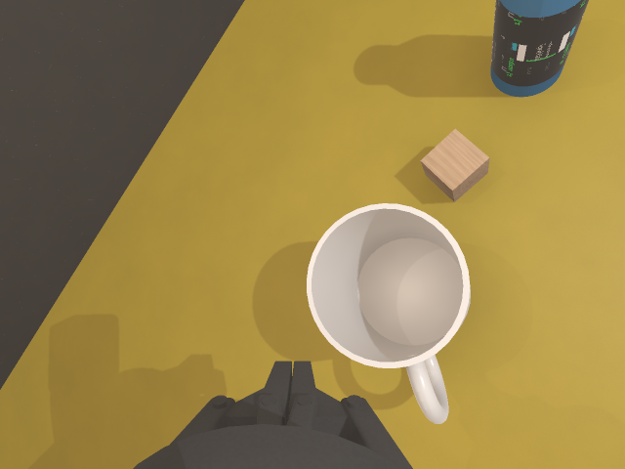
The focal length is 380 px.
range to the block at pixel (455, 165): 26.1 centimetres
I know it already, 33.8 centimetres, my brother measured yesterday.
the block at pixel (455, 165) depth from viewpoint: 33.8 centimetres
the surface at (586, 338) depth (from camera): 31.4 centimetres
